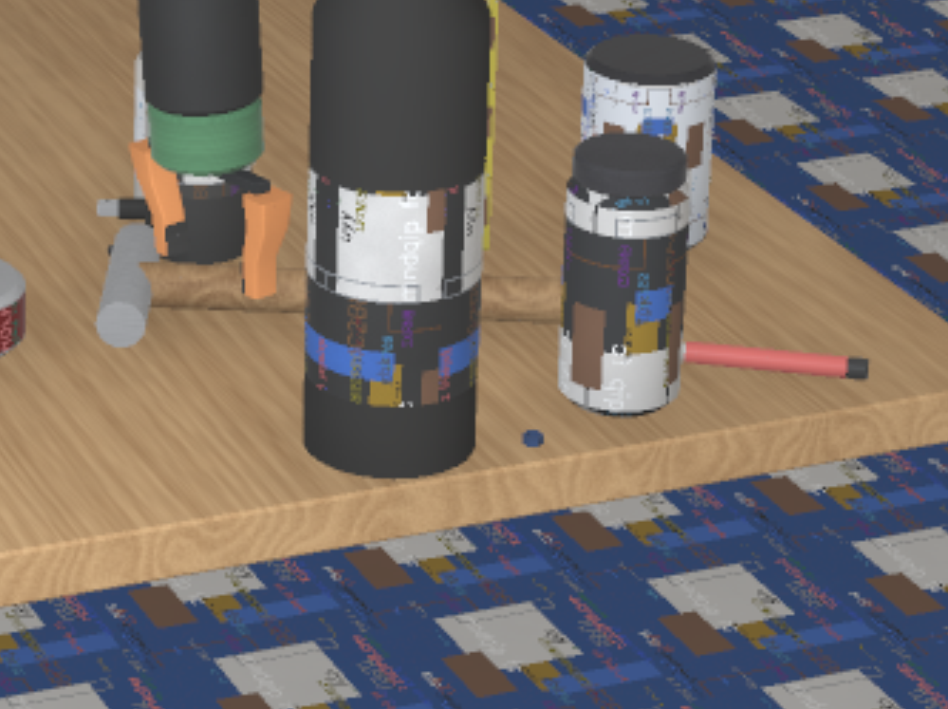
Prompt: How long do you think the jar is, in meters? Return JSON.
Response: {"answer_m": 0.15}

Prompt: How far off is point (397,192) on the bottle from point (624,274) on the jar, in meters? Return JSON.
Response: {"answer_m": 0.16}

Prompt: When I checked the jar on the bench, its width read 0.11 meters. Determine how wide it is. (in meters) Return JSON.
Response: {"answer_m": 0.11}

